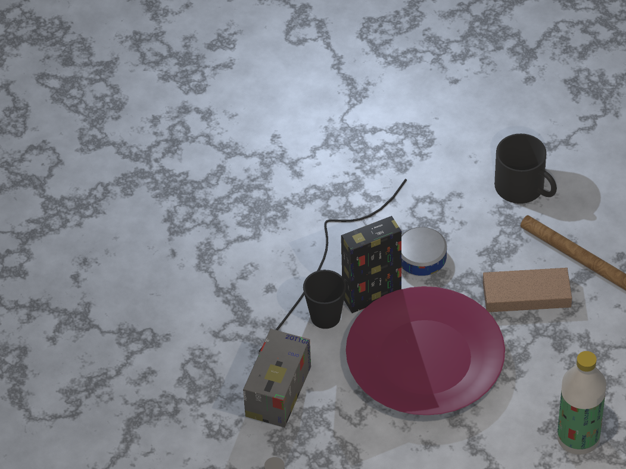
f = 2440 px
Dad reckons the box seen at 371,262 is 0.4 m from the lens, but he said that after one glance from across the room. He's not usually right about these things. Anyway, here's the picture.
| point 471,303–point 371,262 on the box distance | 0.2 m |
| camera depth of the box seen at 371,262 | 4 m |
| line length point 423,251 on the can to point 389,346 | 0.2 m |
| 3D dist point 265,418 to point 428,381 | 0.3 m |
